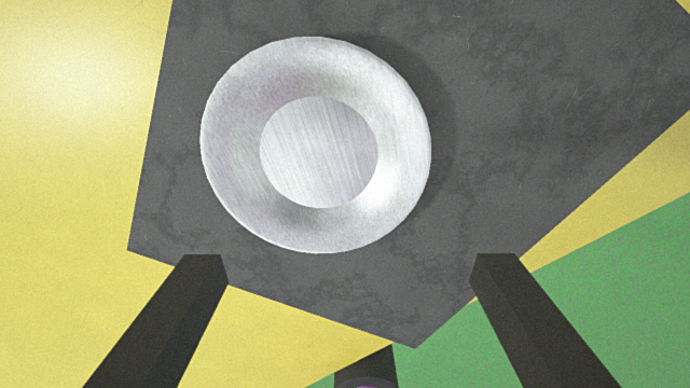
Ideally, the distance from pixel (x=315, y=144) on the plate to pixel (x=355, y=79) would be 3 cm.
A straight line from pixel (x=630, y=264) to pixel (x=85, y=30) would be 219 cm long.
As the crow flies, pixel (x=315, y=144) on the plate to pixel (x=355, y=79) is 6 cm.
